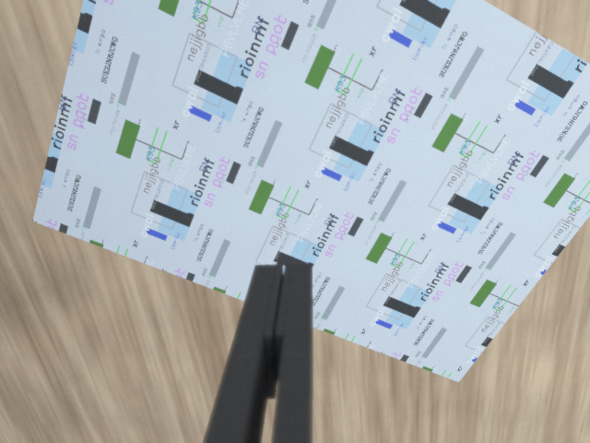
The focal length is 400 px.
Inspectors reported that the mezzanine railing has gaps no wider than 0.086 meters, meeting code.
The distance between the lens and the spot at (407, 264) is 0.249 meters.
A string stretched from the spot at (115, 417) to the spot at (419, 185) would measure 0.273 meters.
